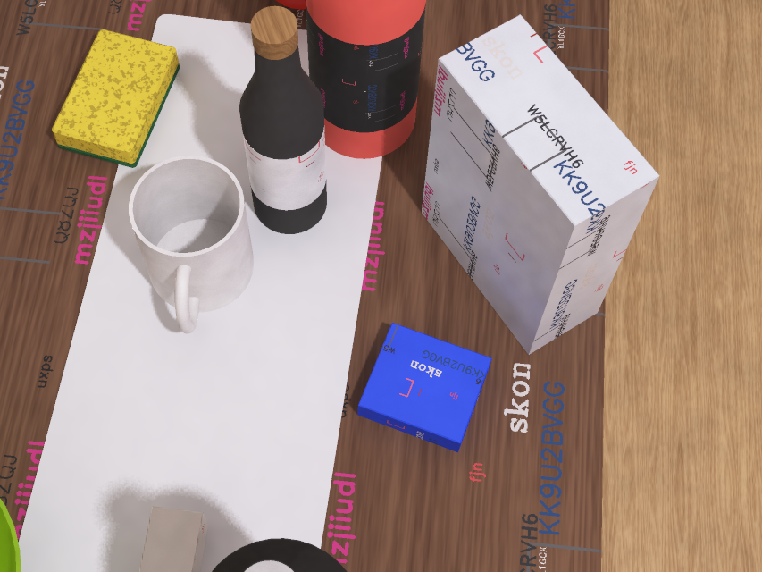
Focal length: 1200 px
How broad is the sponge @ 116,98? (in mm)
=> 75 mm.
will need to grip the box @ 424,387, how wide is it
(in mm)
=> 79 mm.
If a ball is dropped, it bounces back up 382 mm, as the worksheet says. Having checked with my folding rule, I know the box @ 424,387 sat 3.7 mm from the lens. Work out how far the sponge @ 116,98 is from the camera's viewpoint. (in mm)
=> 992 mm.
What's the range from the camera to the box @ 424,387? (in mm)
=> That 3.7 mm doesn't fit this picture. I'd estimate 889 mm.
